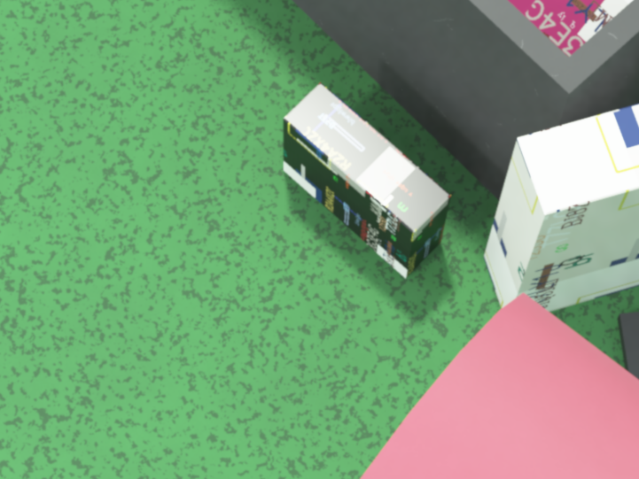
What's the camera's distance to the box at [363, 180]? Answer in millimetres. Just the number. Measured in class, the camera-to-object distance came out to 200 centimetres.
2000
